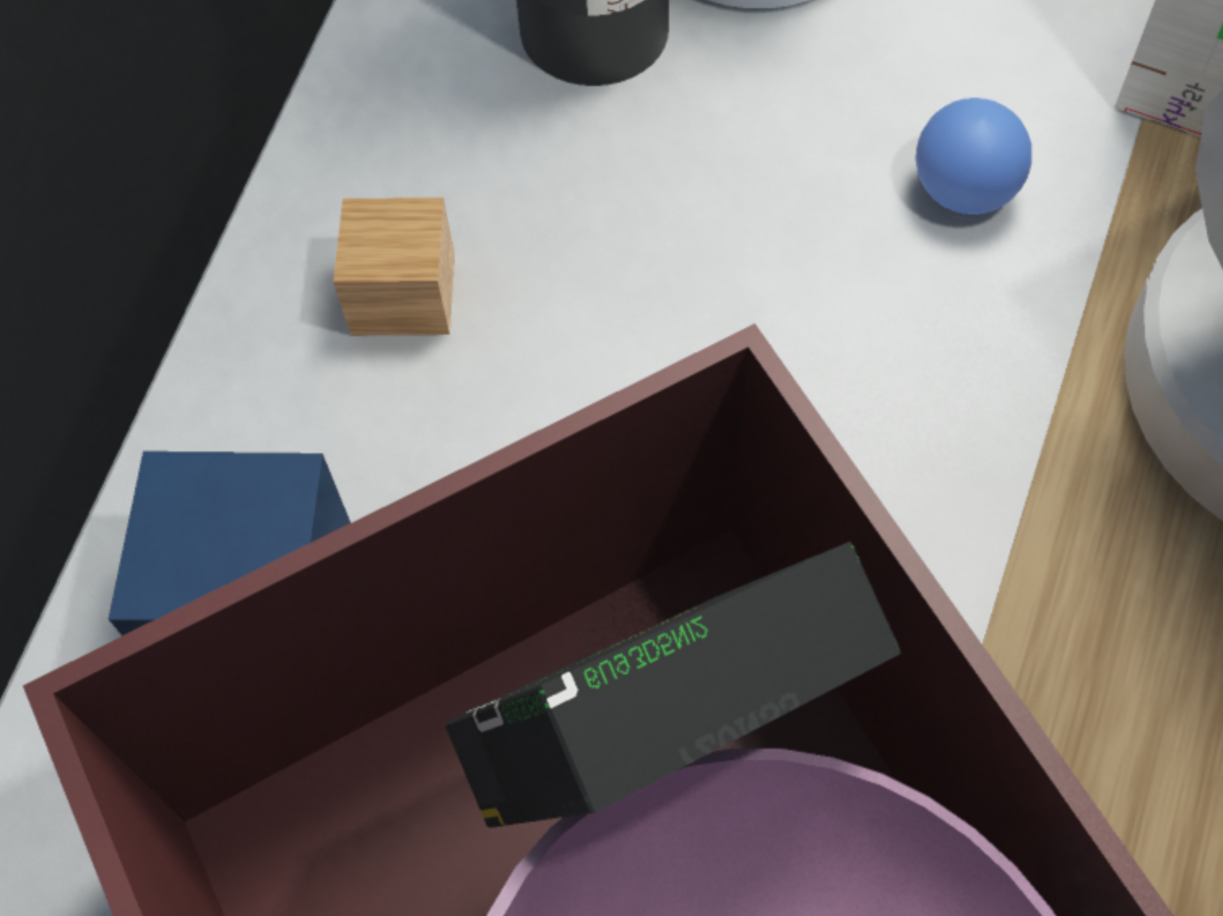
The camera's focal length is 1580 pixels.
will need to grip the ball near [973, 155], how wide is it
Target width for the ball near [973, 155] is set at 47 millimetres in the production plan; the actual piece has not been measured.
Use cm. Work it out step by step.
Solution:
Distance ≈ 56.9 cm
Endpoints: (916, 155), (1032, 155)
Size in the image = 1032 - 916 = 116 px
Real size = distance · size in the image / focal length = 56.9 · 116 / 1580 = 4.2 cm
